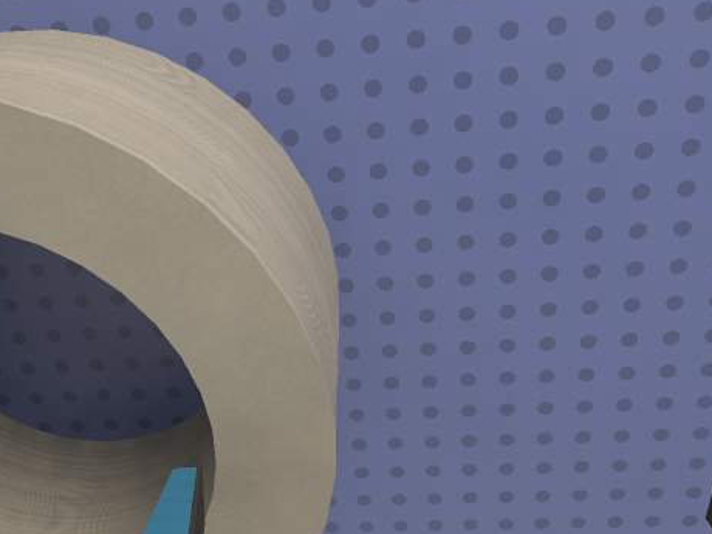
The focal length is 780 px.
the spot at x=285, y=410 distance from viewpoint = 0.115m
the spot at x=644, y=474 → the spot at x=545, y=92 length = 0.091m
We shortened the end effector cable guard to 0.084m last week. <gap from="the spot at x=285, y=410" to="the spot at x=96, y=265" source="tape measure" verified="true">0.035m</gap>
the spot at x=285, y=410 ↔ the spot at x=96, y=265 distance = 0.035m
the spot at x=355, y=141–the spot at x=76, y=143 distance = 0.062m
